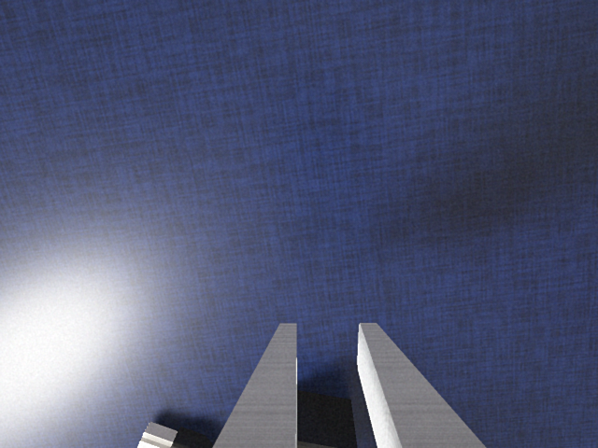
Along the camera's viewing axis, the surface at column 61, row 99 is 14.3 centimetres out.
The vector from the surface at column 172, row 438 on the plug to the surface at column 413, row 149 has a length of 17.7 centimetres.
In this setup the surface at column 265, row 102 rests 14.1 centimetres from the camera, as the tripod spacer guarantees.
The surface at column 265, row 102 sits 14.1 centimetres from the camera.
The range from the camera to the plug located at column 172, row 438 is 17.8 centimetres.
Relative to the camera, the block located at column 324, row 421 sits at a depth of 15.9 centimetres.
